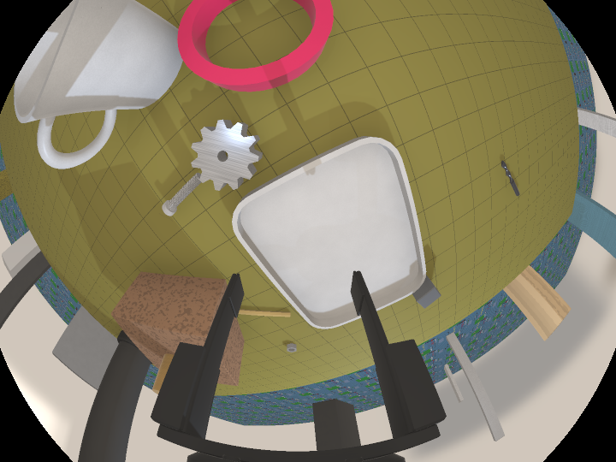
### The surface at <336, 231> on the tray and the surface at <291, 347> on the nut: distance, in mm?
roughly 175 millimetres

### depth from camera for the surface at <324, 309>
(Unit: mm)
roughly 208 millimetres

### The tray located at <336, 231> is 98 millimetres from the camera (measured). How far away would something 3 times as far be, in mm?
294 millimetres

